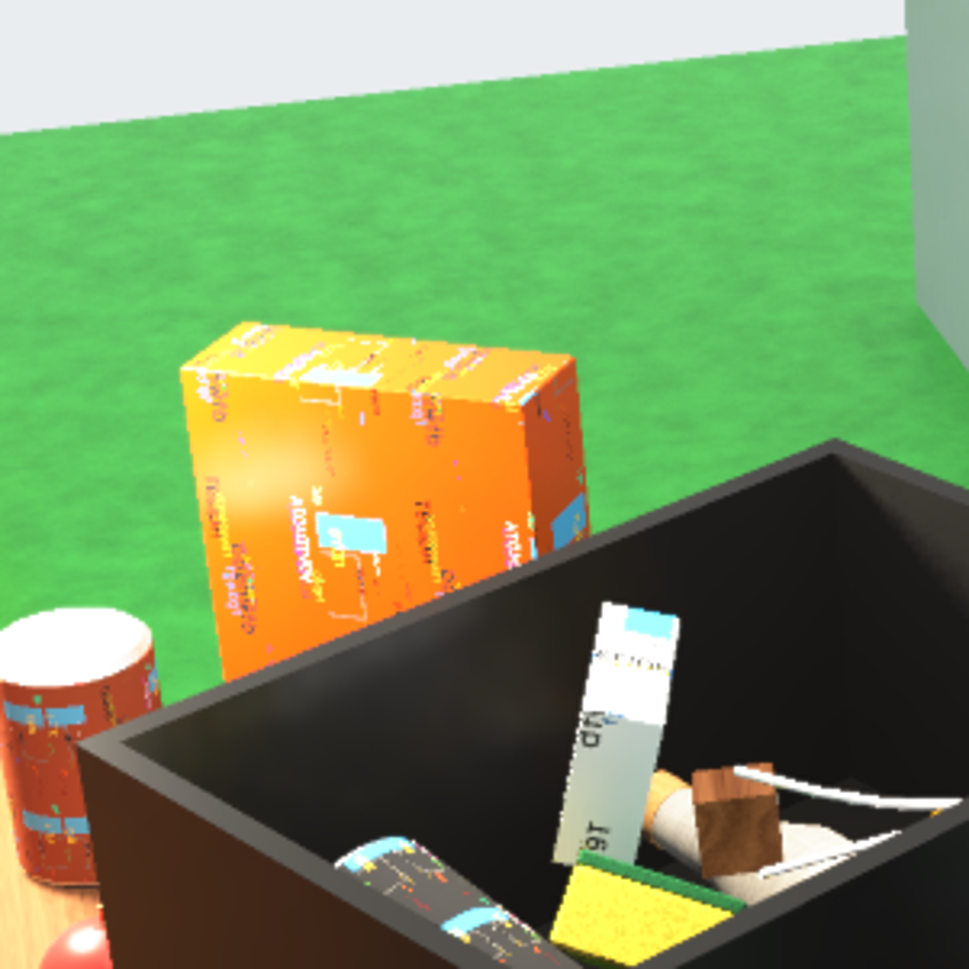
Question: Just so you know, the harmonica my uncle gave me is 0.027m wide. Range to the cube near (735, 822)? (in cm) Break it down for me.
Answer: True size ≈ 3.4 cm
Edges: (696, 826), (778, 814)
Size in pixels = √((778 − 696)² + (826 − 814)²) = 83 px
Focal length ≈ 3630 px
Depth = focal length × true size / size in pixels = 3630 × 3.4 / 83 = 148.7 cm
